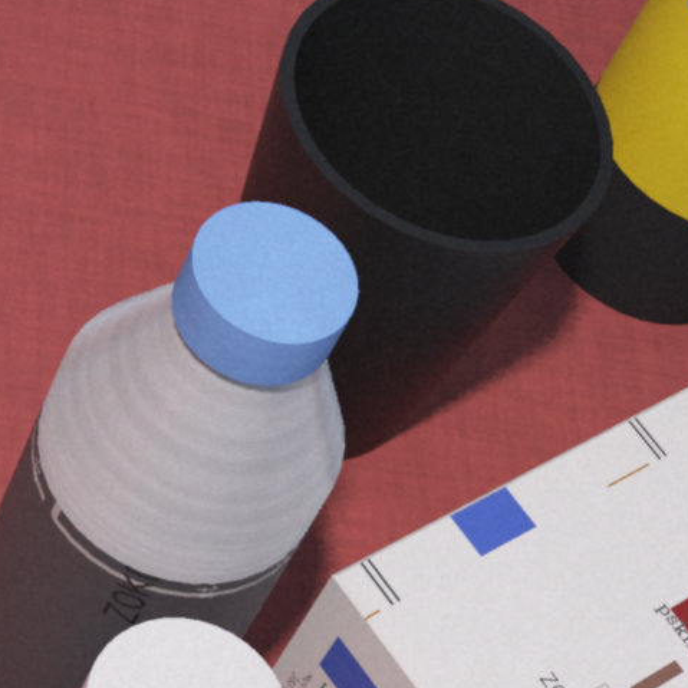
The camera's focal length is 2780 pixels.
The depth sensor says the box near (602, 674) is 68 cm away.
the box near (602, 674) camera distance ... 68 cm.
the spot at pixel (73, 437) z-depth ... 60.5 cm.
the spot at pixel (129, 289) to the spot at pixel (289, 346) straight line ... 23.1 cm.
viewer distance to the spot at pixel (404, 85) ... 75.8 cm.
